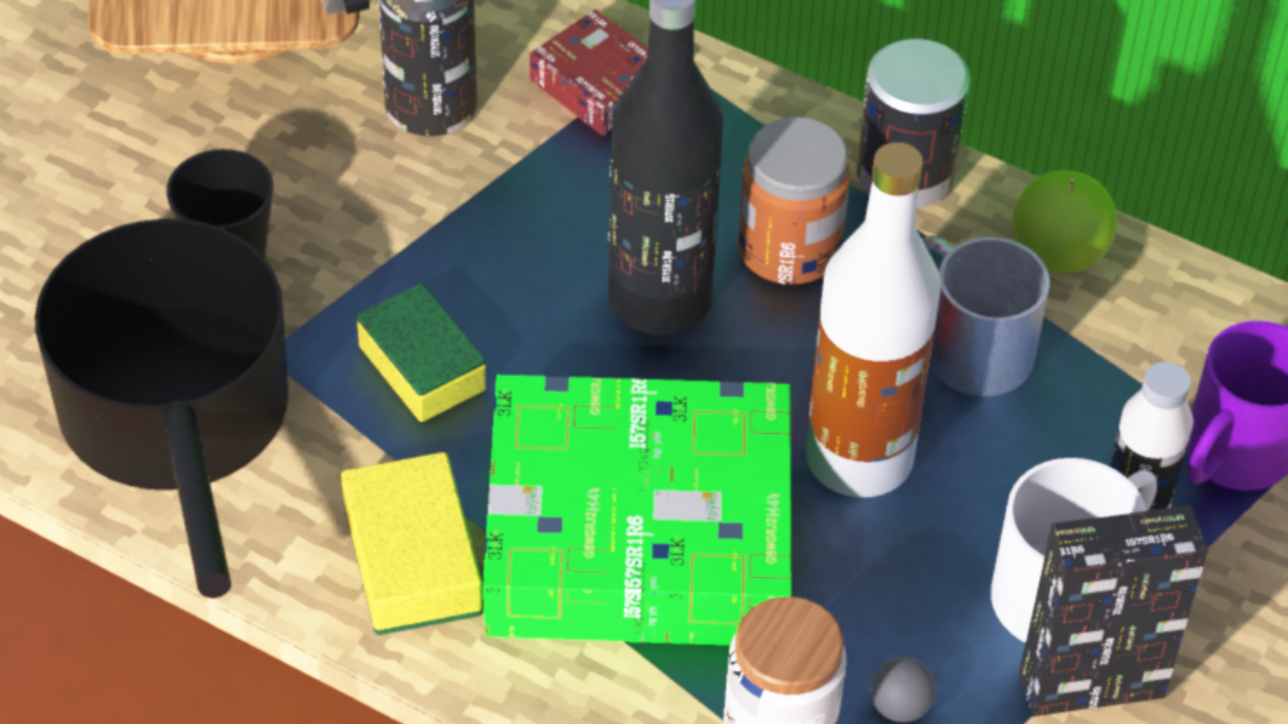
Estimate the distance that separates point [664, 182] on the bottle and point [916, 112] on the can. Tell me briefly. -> 23 cm or so.
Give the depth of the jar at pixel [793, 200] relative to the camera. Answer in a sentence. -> The camera is 221 cm from the jar at pixel [793, 200].
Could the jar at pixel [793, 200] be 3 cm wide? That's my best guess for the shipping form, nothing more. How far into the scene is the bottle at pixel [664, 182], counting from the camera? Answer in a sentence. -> It's 212 cm away.
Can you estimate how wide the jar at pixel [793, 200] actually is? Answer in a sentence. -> It measures about 8 cm.
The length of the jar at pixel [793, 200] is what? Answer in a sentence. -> It measures roughly 12 cm.
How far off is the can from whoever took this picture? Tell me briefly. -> About 224 cm from the camera.
